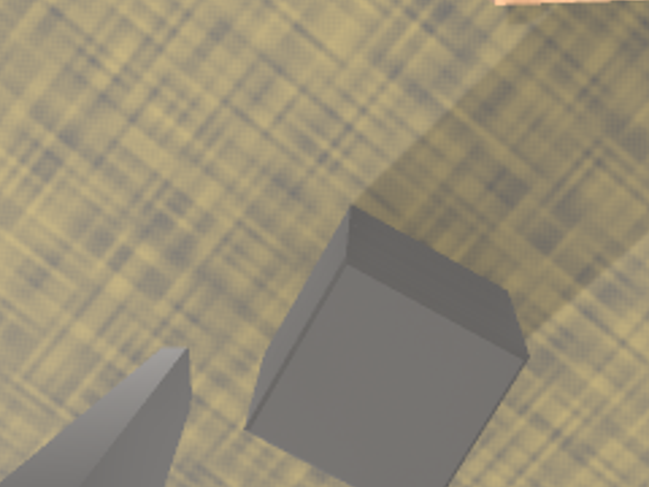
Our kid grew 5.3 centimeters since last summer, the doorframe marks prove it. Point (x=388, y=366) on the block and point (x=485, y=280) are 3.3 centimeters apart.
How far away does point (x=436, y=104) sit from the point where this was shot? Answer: 18.2 centimeters
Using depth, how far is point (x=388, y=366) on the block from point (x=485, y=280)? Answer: 3.3 centimeters
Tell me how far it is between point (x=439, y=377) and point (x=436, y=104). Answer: 4.6 centimeters
